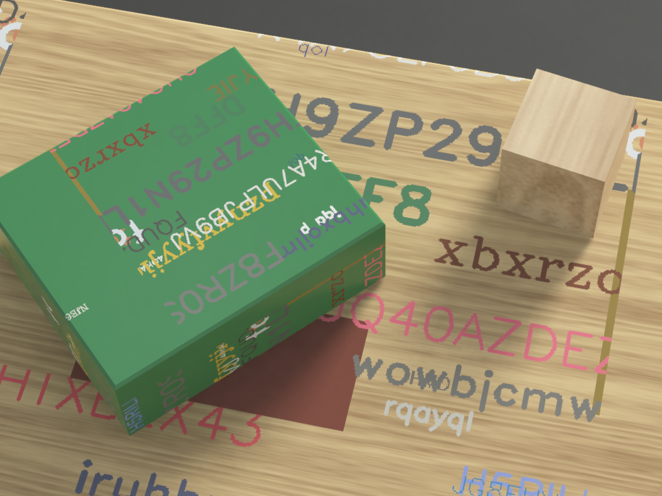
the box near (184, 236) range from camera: 42 cm
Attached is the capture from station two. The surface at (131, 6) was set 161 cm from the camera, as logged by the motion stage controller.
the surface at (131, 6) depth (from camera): 161 cm
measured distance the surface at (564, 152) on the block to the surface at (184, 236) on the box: 10 cm
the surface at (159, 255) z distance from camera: 42 cm
